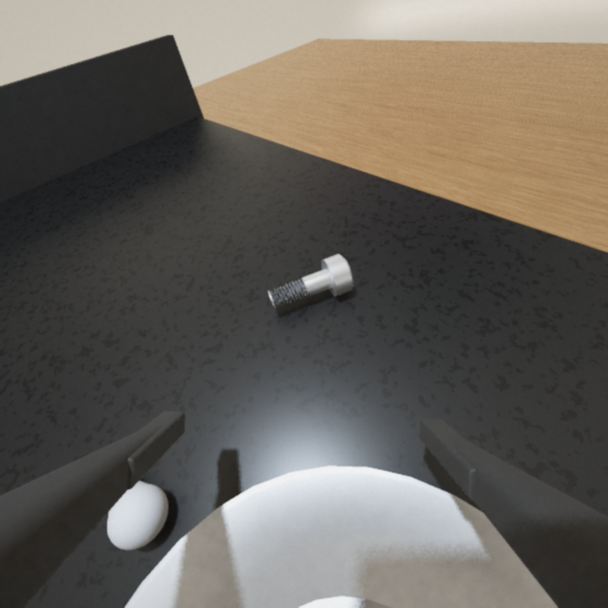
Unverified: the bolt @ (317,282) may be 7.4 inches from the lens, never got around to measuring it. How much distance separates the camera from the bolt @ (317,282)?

8.4 inches

